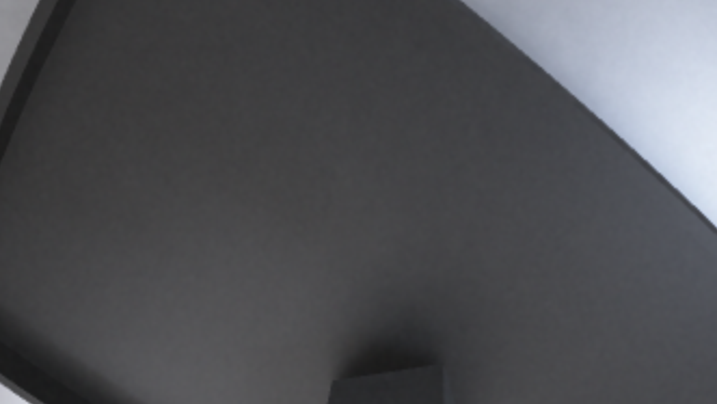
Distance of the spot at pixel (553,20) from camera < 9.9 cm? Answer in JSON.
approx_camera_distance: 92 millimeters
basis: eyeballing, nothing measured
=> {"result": false}
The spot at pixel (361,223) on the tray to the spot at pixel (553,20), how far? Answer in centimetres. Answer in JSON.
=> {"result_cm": 6.8}
